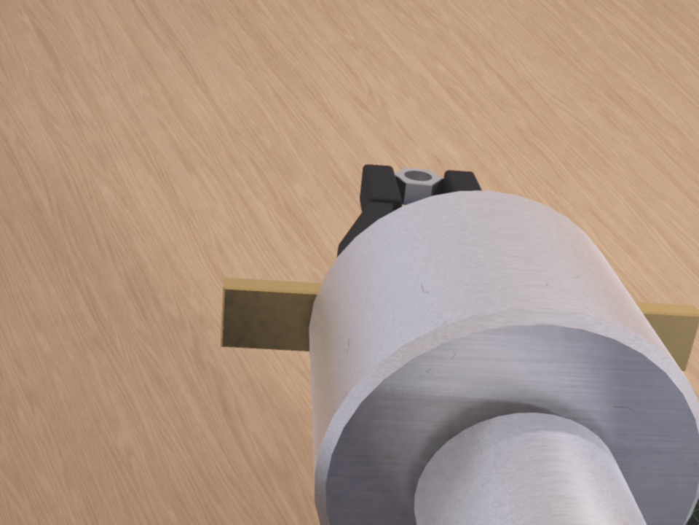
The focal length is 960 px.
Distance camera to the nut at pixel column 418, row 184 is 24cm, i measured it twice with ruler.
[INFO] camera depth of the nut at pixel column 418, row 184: 24cm
